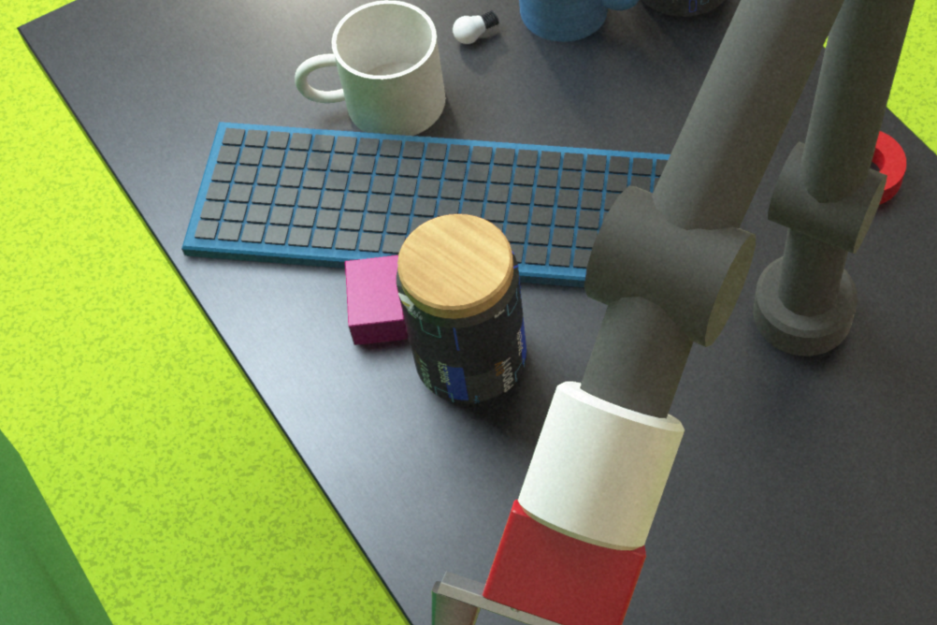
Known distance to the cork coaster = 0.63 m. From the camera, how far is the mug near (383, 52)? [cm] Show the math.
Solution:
True size ≈ 10.5 cm
Edge pixels: (333, 36), (444, 101)
Size in the image = √((444 − 333)² + (101 − 36)²) = 129 px
Focal length ≈ 1450 px
Depth = focal length × true size ÷ size in the image = 1450 × 10.5 ÷ 129 = 118.0 cm
